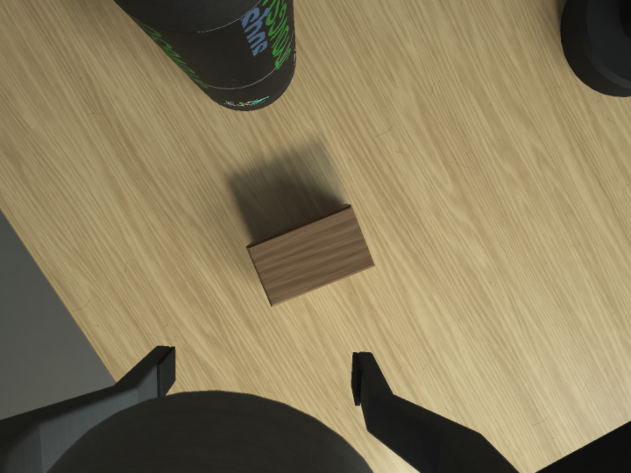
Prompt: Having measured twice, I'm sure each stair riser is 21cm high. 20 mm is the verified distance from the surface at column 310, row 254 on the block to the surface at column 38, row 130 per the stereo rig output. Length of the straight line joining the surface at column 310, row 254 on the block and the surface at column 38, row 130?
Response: I think there's been a mix-up: it looks like 19.6cm, not 20 mm.

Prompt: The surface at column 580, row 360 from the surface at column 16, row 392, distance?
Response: 149cm

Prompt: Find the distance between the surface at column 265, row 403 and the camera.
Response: 6.4cm

